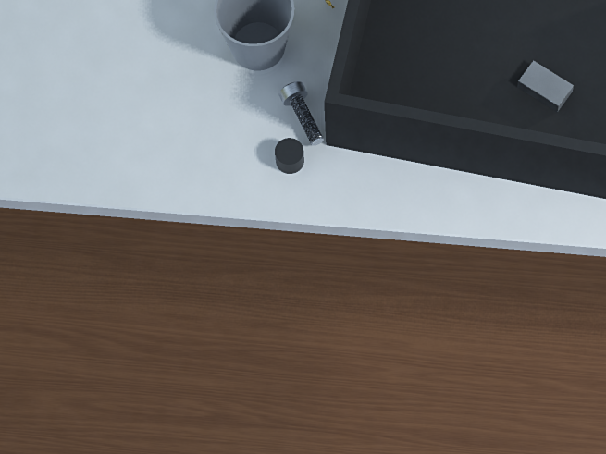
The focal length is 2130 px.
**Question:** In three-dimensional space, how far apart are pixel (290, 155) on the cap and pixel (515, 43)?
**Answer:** About 30 centimeters.

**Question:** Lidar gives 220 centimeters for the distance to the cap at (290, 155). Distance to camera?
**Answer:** 220 centimeters.

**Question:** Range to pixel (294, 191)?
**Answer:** About 221 centimeters.

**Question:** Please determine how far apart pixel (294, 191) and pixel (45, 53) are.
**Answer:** About 31 centimeters.

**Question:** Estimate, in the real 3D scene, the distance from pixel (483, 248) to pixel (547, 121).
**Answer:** About 78 centimeters.

